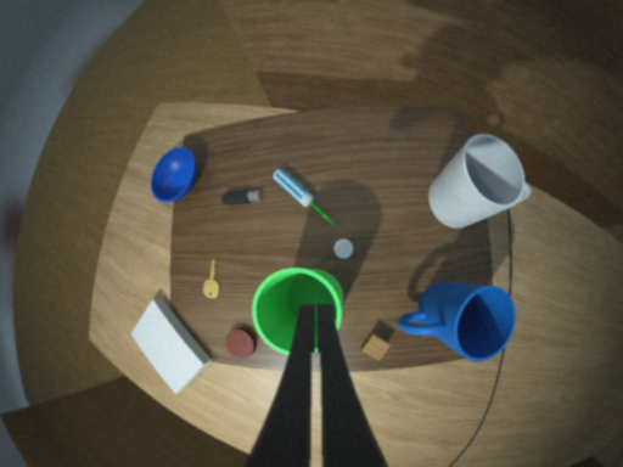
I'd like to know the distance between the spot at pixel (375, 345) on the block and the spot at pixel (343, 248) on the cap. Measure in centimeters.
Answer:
I'd say 11.9 centimetres.
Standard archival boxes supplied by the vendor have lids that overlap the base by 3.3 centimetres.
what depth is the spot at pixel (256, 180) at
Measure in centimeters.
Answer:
Somewhere near 32.3 centimetres.
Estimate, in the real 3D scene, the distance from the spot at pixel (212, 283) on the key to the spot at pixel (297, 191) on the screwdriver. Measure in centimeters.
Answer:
Just about 16.8 centimetres.
